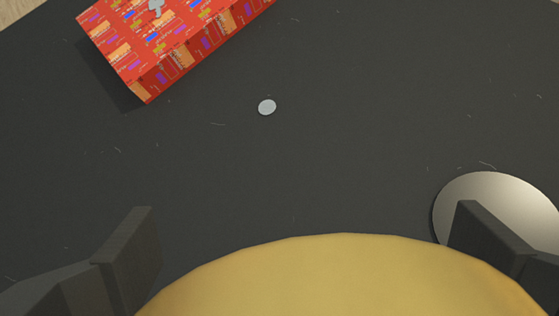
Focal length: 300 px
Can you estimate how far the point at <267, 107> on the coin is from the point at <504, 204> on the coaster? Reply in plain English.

Straight-line distance, the point at <504, 204> on the coaster to the point at <267, 107> on the coin: 24.7 centimetres.

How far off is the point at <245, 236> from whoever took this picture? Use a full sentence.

The range from the camera to the point at <245, 236> is 29.3 centimetres.

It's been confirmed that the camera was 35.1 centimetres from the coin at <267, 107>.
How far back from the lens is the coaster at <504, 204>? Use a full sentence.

The camera sees the coaster at <504, 204> at a depth of 24.8 centimetres.

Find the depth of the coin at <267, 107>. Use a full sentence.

The range from the camera to the coin at <267, 107> is 35.1 centimetres.

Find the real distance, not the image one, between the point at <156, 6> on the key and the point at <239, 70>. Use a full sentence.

The Euclidean distance from the point at <156, 6> on the key to the point at <239, 70> measures 15.9 centimetres.

